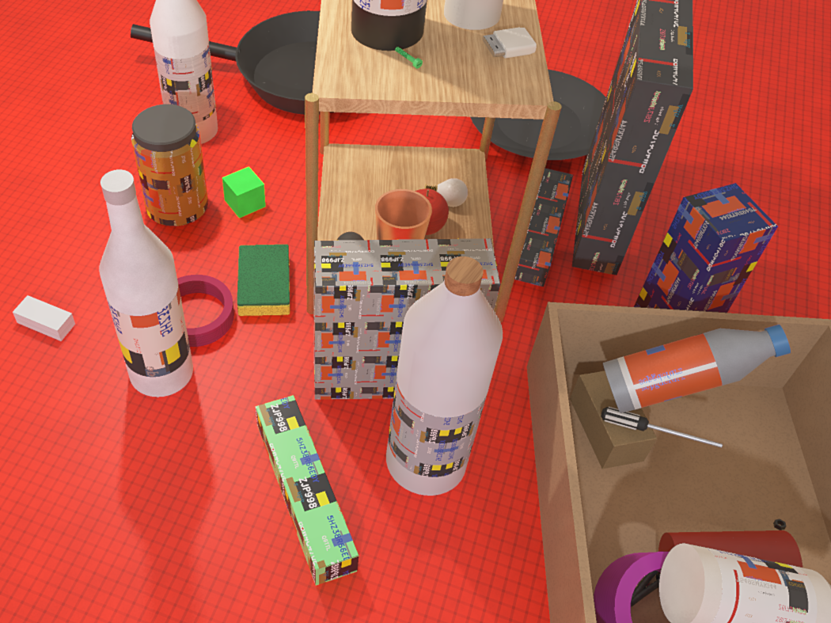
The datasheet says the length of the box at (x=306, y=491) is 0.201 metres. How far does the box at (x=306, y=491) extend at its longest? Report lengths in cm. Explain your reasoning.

Real size ≈ 20.1 cm (as stated)
There's nothing to calculate: the length is 20.1 cm.
